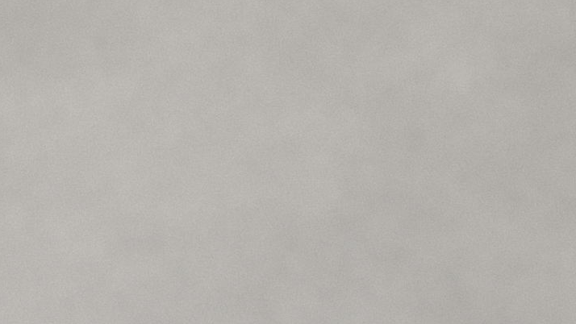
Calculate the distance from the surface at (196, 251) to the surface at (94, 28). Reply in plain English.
They're about 5.9 inches apart.
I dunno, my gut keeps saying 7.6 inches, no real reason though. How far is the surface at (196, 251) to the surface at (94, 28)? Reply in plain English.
5.9 inches
